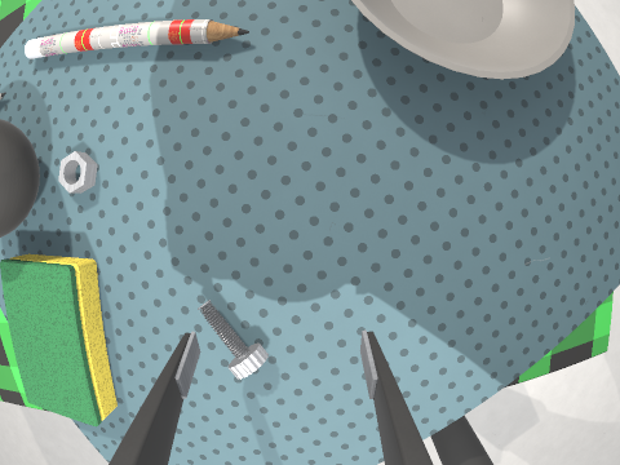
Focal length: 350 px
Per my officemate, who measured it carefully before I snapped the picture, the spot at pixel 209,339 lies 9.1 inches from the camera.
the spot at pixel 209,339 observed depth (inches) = 9.1
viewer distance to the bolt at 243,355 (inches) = 8.3
